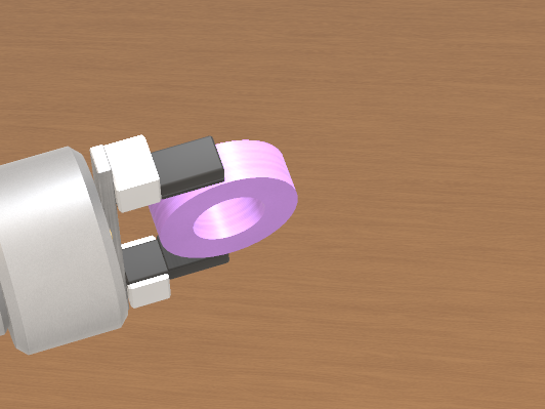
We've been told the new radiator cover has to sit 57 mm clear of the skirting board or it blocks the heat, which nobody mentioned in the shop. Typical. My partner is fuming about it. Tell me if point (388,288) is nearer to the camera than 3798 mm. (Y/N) Y.
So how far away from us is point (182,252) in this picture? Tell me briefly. The camera is 1232 mm from point (182,252).
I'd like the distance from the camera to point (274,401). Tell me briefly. That's 2983 mm.
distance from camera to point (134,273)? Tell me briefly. The camera is 1244 mm from point (134,273).
